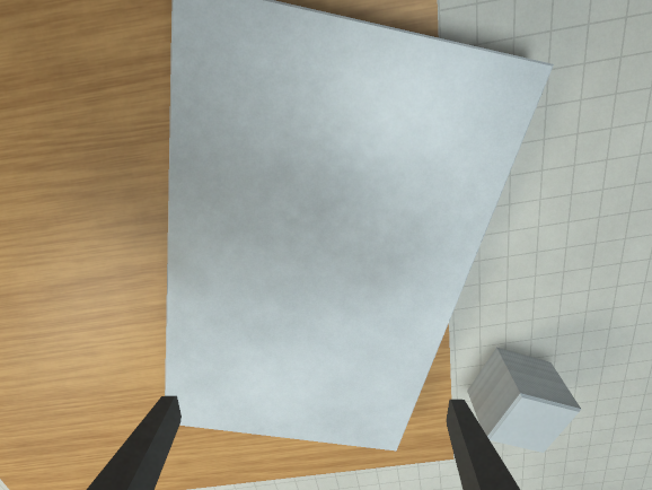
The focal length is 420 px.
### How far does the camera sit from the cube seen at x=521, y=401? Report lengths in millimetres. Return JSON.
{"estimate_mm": 229}

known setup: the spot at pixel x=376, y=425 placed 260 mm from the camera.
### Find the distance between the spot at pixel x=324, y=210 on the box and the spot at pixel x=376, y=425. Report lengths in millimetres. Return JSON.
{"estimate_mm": 147}

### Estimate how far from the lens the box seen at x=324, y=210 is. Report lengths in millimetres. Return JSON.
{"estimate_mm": 193}

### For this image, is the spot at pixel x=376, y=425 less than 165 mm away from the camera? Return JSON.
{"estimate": false}

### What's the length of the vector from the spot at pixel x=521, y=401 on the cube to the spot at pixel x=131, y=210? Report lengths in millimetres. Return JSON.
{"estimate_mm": 230}

